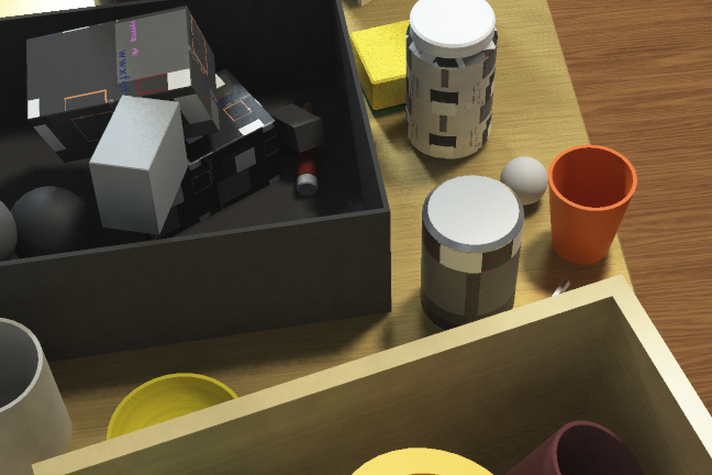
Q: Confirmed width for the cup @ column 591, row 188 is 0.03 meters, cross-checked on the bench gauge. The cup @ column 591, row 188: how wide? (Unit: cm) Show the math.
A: True span = 3.0 cm (given)
So the width is 3.0 cm.
